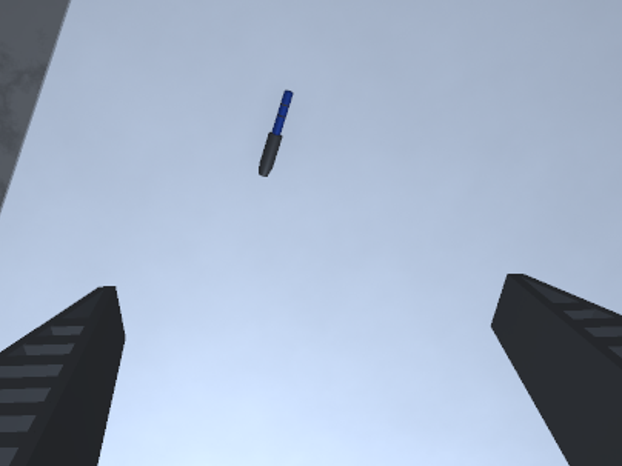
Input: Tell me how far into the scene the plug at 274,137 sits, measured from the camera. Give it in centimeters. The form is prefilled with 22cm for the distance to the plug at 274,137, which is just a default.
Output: 28cm
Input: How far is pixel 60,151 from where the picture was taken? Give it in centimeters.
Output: 27cm
